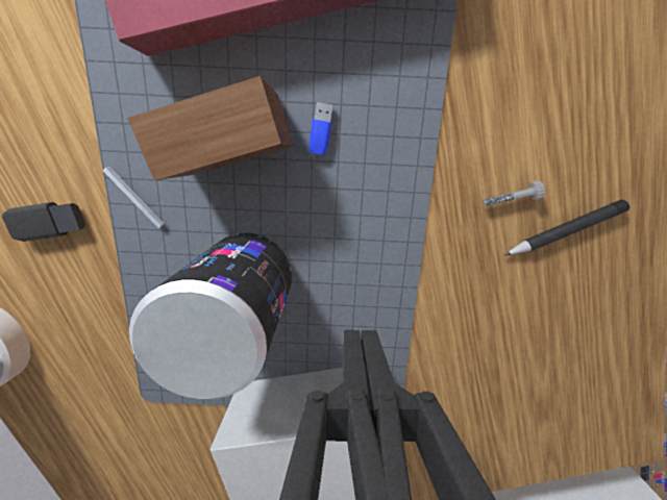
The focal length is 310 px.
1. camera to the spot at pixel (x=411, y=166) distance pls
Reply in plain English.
The scene depth at the spot at pixel (x=411, y=166) is 9.5 inches.
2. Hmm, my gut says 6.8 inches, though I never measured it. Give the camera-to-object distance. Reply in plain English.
The range from the camera to the spot at pixel (x=411, y=166) is 9.5 inches.
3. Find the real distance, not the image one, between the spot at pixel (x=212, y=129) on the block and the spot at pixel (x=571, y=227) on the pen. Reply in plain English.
From the spot at pixel (x=212, y=129) on the block to the spot at pixel (x=571, y=227) on the pen it is 10.8 inches.
